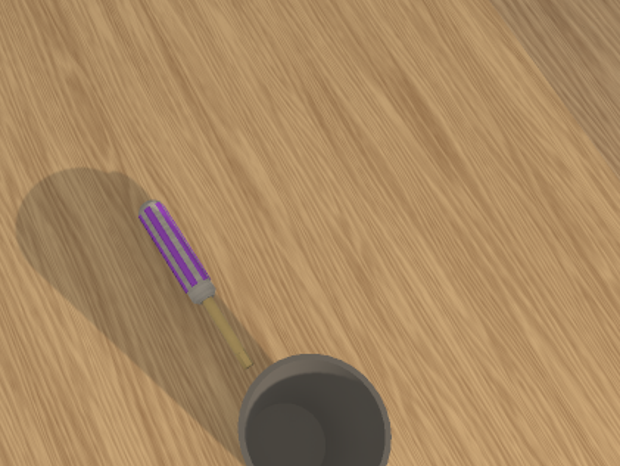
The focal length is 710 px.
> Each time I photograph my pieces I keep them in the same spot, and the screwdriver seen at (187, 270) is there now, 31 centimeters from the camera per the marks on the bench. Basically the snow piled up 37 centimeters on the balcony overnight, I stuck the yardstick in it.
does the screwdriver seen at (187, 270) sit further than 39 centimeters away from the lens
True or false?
false
